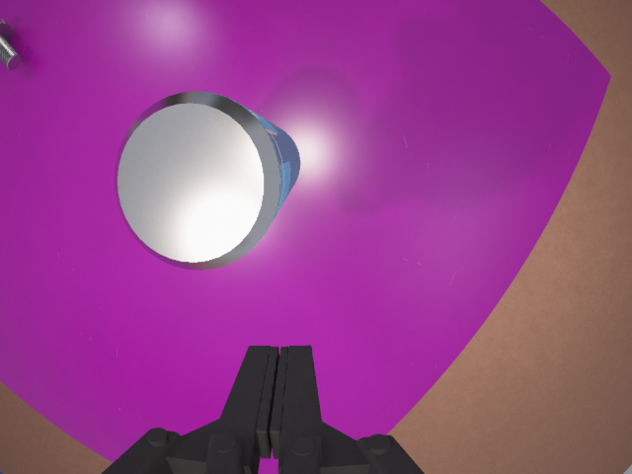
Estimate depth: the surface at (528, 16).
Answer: ~182mm
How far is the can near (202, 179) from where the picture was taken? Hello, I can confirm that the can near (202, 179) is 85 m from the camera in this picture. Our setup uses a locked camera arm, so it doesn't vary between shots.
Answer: I think there's been a mix-up: it looks like 85mm, not 85 m.
